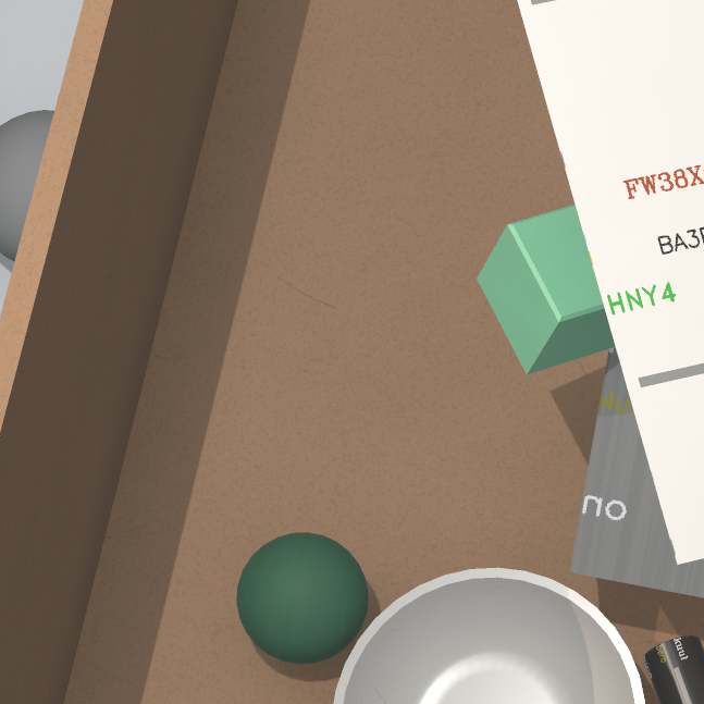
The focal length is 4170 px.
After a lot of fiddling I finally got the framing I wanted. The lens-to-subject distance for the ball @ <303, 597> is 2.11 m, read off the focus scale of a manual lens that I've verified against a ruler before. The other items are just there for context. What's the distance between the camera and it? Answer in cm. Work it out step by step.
Depth ≈ 211.0 cm (as stated)
No estimate is needed, so the answer is 211.0 cm.
